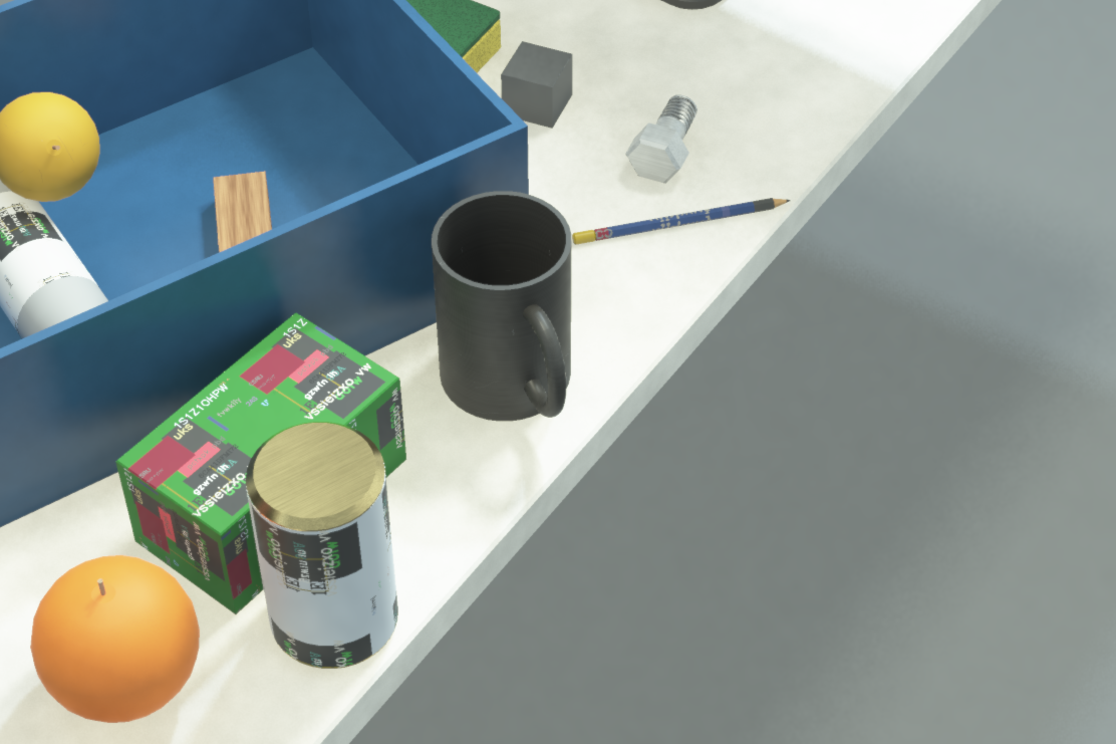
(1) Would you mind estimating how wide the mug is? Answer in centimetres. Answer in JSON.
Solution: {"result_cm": 7.2}
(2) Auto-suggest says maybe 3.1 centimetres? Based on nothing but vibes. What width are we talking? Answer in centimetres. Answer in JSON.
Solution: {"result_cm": 7.2}
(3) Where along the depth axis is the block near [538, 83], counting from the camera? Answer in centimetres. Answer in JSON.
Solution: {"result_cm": 132.2}
